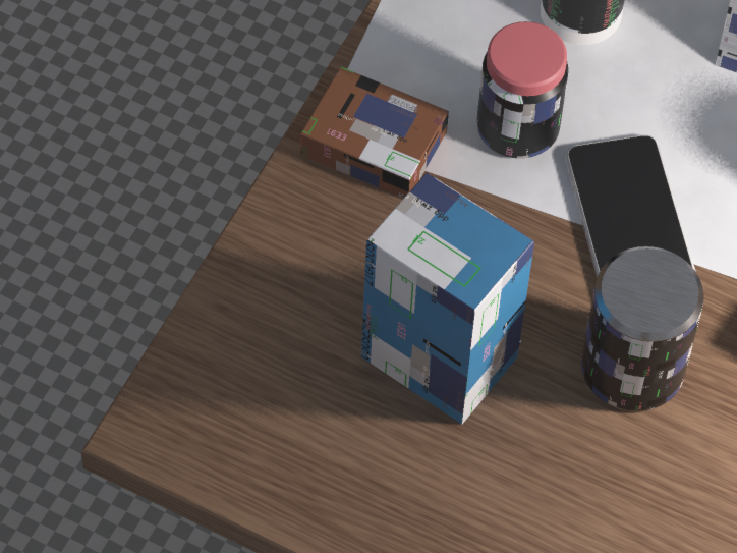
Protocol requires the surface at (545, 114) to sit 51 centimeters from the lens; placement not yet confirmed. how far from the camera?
200 centimeters.

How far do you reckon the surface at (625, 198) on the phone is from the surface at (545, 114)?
9 centimeters.

